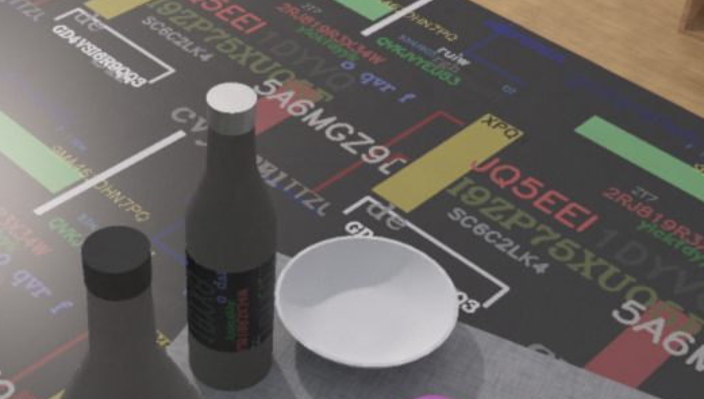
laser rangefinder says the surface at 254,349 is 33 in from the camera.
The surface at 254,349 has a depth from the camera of 33 in.
